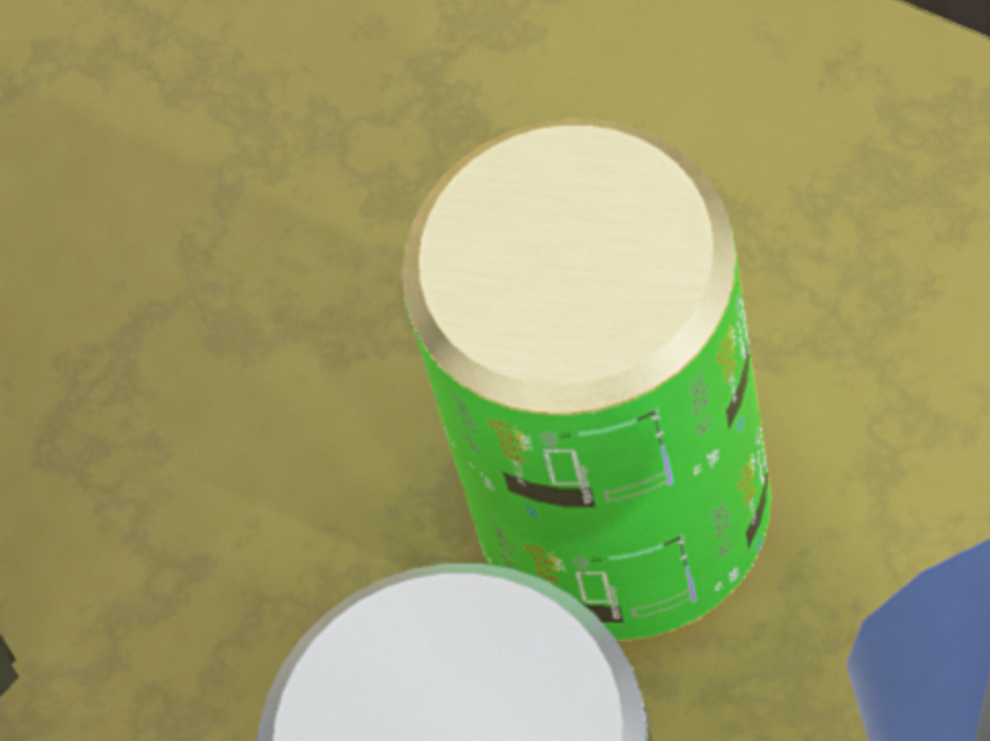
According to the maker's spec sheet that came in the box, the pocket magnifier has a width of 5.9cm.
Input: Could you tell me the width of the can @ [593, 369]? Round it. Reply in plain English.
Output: Around 6cm across.
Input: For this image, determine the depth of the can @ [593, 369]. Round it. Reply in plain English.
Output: That's 73cm.
